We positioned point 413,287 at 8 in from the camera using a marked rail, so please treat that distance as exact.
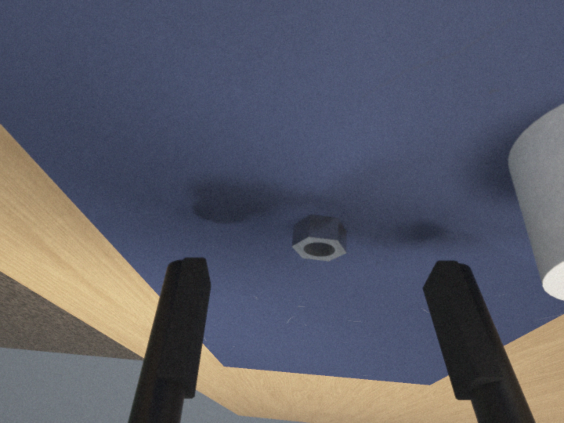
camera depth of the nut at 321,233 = 5.7 in
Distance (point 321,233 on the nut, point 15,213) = 5.6 in
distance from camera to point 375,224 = 6 in
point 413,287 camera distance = 8 in
